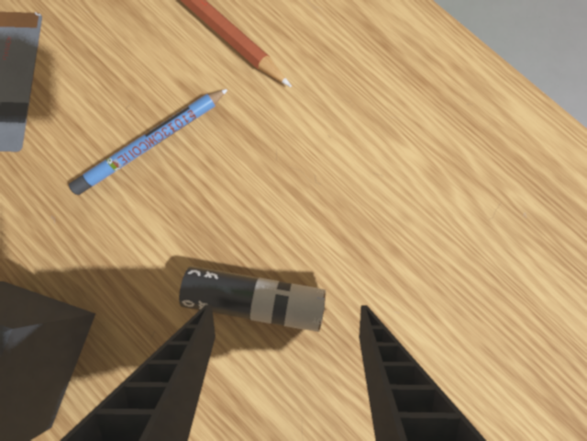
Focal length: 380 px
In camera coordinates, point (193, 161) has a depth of 21.4 cm.
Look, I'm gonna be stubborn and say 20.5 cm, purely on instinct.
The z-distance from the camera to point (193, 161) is 21.4 cm.
